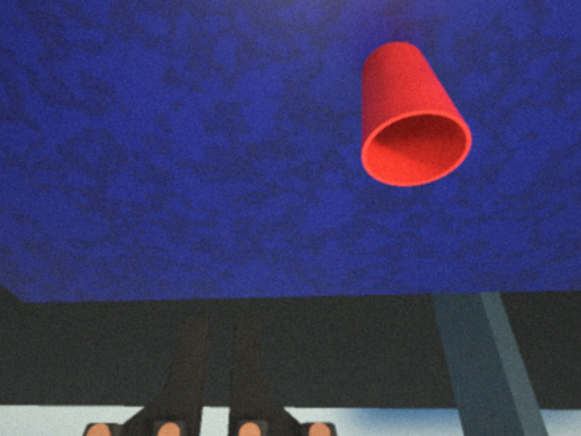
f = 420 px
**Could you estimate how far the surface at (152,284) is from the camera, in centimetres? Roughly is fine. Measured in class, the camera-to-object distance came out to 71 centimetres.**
71 centimetres.

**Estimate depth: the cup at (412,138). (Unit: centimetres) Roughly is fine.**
Approx. 36 centimetres.

